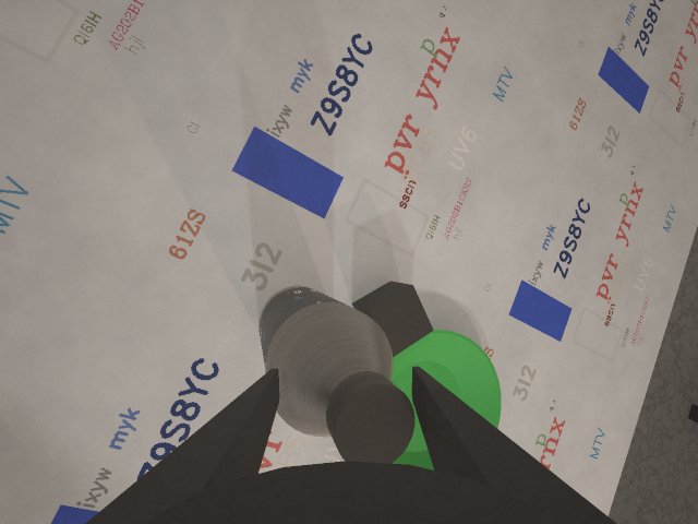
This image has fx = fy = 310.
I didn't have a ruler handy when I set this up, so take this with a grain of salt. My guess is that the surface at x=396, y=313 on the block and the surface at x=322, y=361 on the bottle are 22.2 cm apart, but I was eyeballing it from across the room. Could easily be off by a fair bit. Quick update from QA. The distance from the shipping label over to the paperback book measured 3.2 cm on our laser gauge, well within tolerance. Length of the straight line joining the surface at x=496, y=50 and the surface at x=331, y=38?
19 cm
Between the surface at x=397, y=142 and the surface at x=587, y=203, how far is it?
26.6 cm
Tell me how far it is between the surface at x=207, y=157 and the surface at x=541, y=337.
40.3 cm
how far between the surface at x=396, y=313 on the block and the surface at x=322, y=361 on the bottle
13.9 cm
